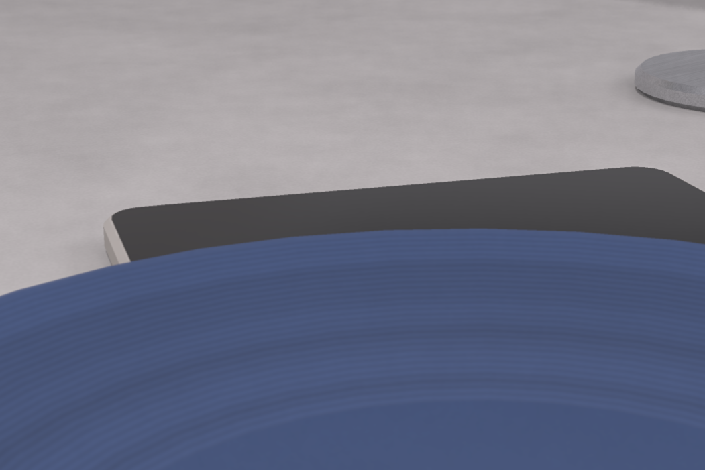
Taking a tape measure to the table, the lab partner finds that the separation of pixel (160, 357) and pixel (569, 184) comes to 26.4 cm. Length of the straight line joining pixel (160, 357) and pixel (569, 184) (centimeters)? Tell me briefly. I'll go with the given 26.4 cm.
